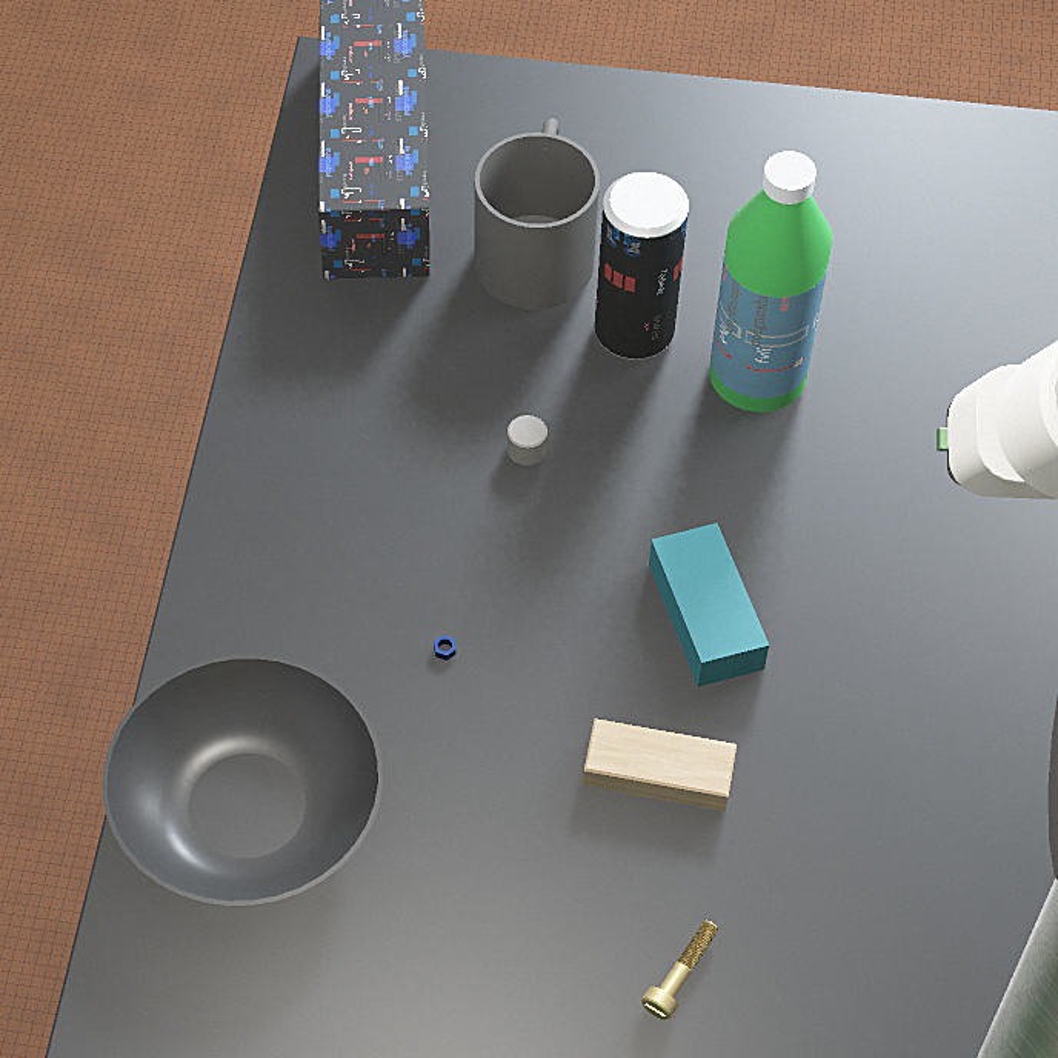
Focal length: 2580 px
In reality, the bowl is 0.16 m wide.
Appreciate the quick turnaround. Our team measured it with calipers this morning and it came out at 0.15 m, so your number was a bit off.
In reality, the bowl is 0.15 m wide.
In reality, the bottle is 0.06 m wide.
